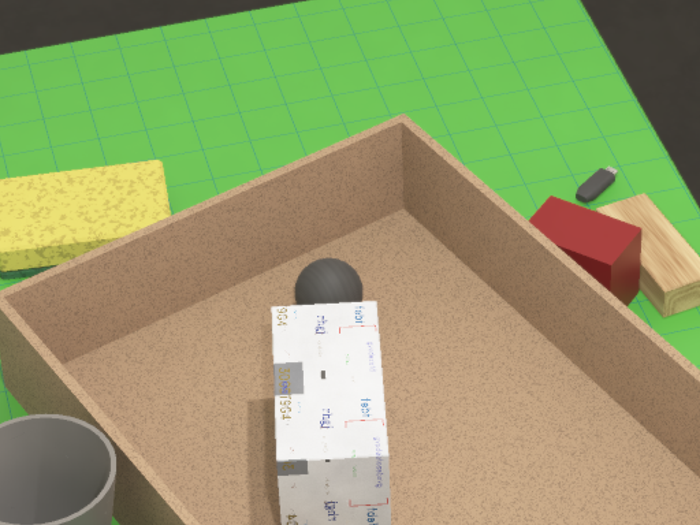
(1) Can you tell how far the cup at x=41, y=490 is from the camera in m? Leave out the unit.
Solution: 1.43
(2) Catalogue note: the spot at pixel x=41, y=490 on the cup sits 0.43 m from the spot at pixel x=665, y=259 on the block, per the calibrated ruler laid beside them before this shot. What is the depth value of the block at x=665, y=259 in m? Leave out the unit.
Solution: 1.61
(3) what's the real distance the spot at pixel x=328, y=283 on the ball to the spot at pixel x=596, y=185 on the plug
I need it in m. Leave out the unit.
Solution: 0.22
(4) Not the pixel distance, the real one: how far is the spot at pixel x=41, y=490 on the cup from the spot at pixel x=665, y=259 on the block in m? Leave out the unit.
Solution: 0.43
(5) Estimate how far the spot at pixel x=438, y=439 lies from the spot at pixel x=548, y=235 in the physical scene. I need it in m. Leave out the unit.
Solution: 0.16
